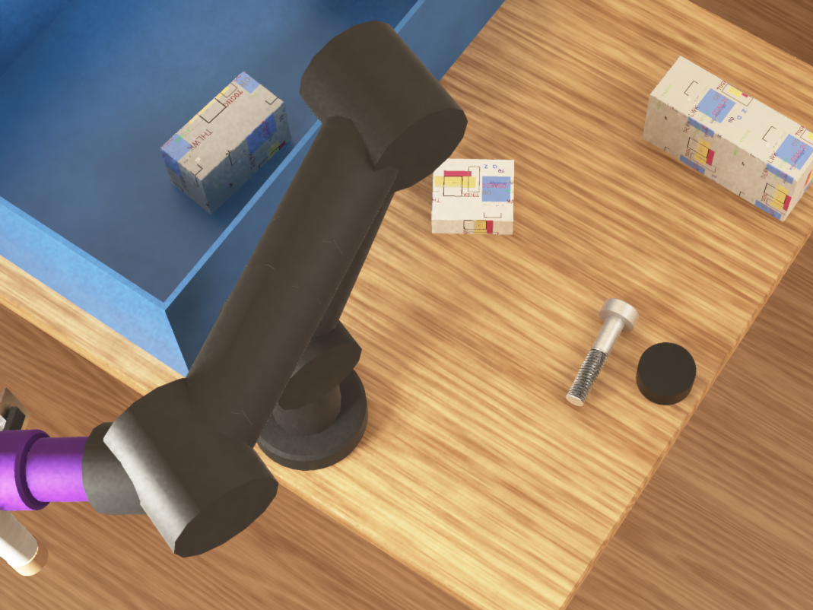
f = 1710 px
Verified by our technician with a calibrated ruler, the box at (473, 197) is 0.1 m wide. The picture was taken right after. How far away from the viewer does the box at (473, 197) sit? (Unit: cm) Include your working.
Physical size ≈ 10.0 cm (from the question)
Edge pixels: (432, 195), (512, 197)
Size in pixels = √((512 - 432)² + (197 - 195)²) = 80 px
Distance from the camera = focal length × physical size / size in pixels = 1710 × 10.0 / 80 = 213.8 cm
